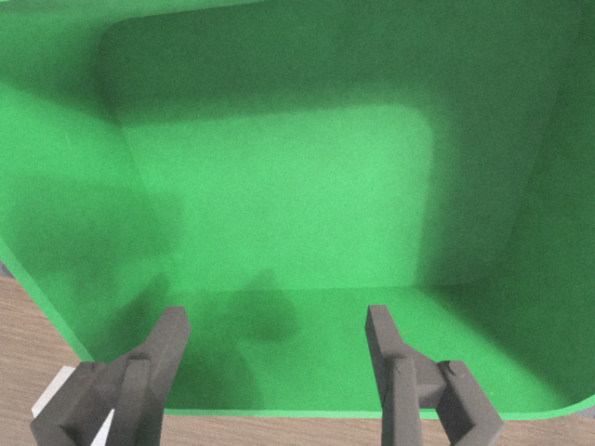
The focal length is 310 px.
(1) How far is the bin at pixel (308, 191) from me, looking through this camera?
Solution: 0.181 meters
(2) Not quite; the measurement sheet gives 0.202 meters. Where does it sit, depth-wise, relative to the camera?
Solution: 0.202 meters
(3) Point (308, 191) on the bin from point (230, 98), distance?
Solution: 0.073 meters
